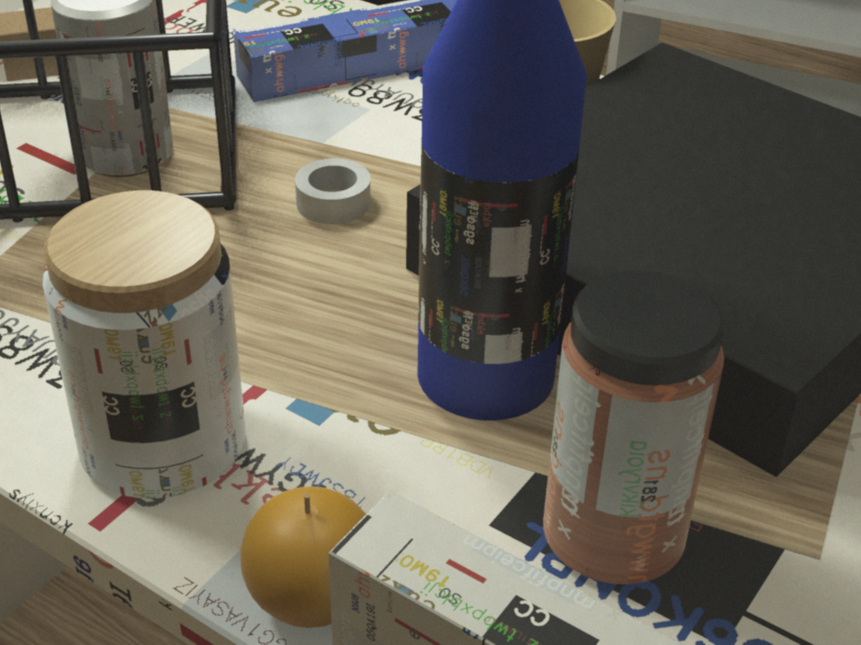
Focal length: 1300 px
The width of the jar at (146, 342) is 84 mm.
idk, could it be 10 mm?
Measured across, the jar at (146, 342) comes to 84 mm.
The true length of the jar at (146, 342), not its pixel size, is 151 mm.
